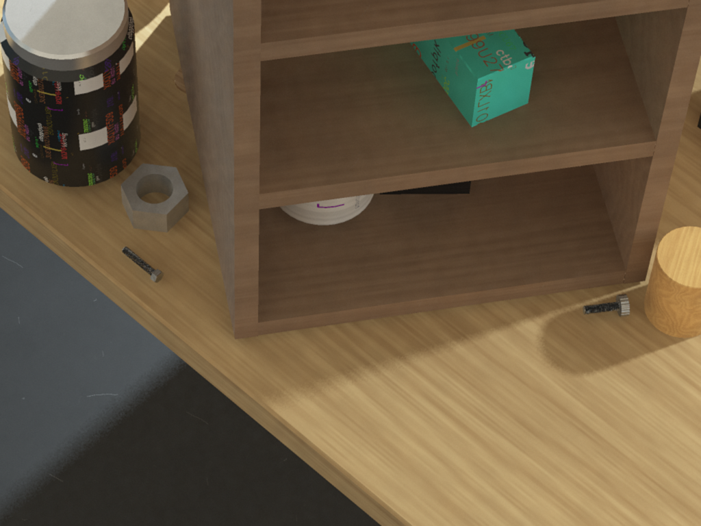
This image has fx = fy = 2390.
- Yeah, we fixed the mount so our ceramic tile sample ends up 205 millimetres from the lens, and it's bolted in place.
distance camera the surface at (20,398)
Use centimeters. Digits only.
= 229
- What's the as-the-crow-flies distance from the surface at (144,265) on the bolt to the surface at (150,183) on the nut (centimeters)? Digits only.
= 6
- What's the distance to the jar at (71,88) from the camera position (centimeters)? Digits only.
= 149
